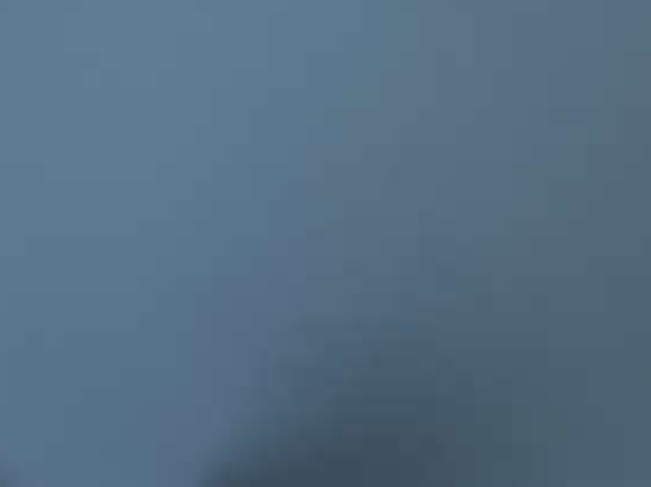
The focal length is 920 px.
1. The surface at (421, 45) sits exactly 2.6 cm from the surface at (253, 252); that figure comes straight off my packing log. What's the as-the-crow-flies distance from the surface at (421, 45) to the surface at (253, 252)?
2.6 cm
